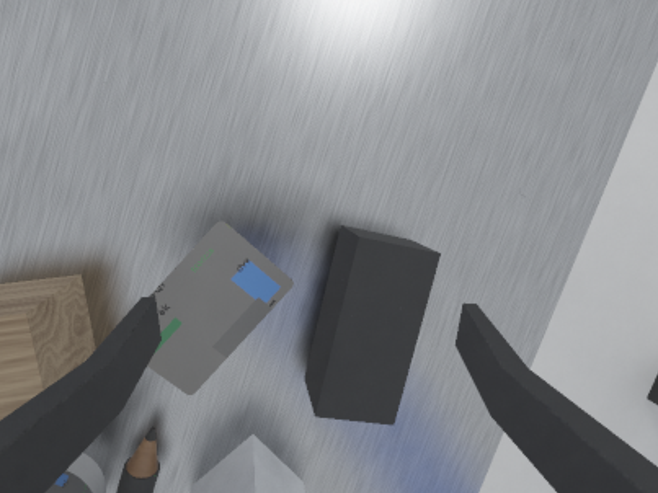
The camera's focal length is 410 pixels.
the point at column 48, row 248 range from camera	7.8 in
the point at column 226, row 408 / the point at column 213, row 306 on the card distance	2.4 in
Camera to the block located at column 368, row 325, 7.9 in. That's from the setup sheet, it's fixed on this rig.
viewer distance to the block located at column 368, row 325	7.9 in
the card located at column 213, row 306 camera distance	8.6 in
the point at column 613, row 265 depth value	51.4 in
